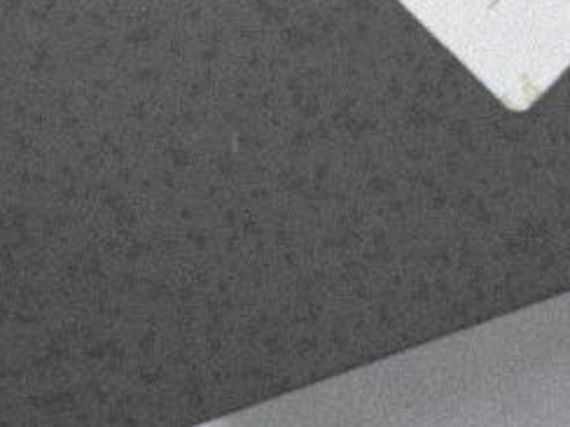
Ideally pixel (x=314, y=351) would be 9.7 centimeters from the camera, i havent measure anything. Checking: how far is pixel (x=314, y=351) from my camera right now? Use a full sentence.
Pixel (x=314, y=351) is at a depth of 22.9 centimeters.
